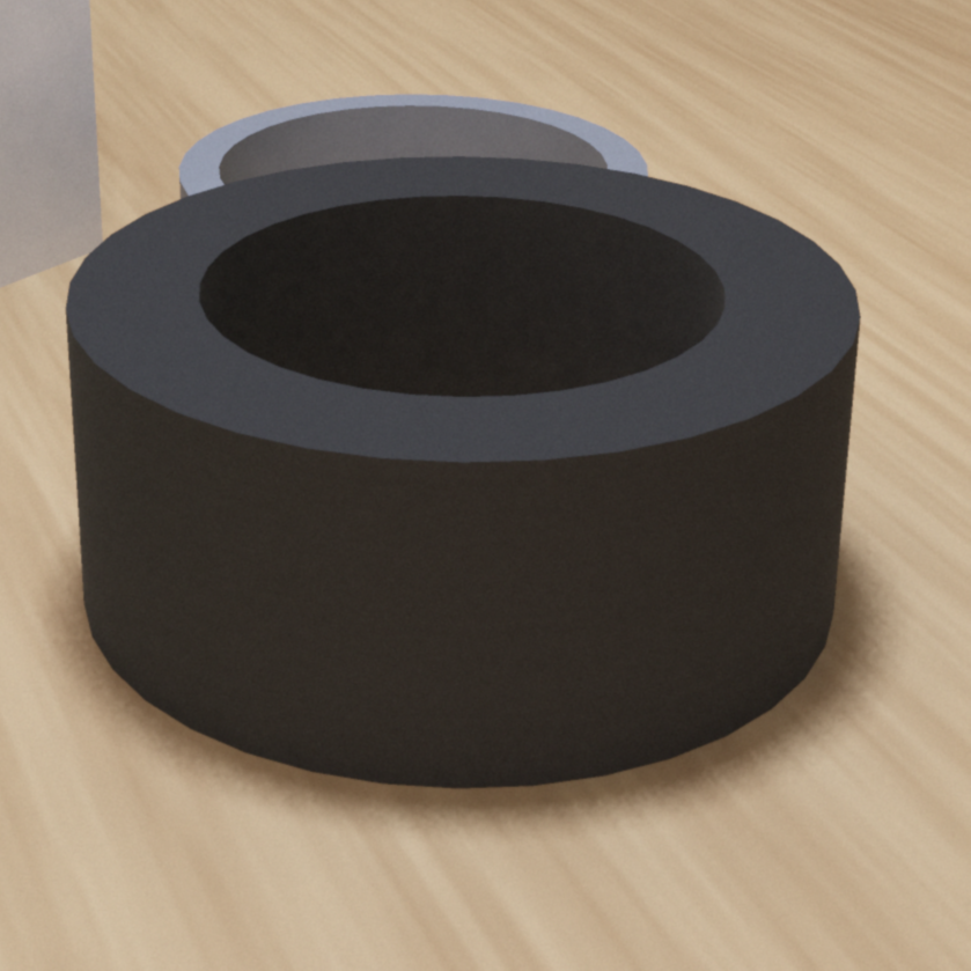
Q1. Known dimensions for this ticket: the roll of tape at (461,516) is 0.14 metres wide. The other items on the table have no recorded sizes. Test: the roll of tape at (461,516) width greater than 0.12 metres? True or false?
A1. True.

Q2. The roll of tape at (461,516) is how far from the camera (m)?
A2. 0.378 metres.

